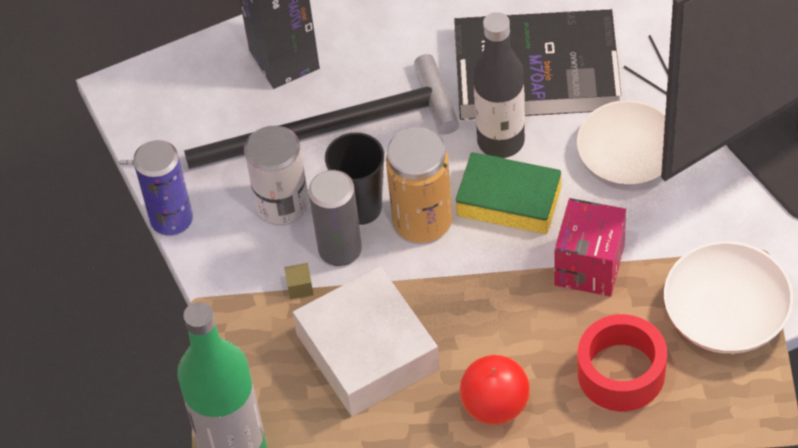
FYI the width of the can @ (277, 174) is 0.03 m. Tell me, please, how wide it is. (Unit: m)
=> 0.03 m, as you mentioned.
